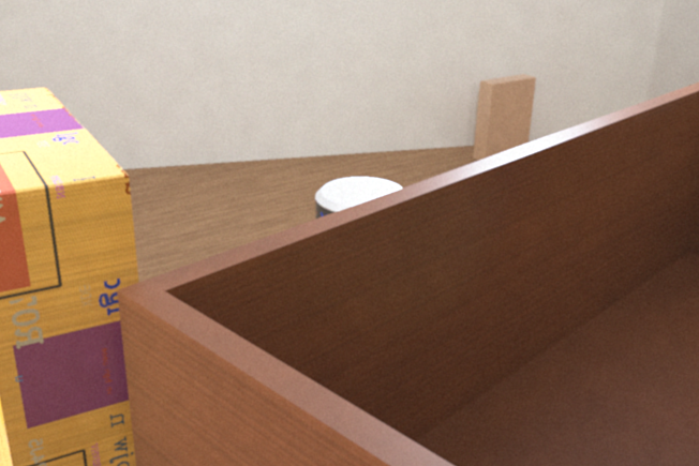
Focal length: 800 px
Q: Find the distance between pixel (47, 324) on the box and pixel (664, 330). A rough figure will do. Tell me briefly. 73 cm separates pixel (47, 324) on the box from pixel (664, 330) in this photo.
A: The segment joining pixel (47, 324) on the box and pixel (664, 330) has a length of 73 cm.
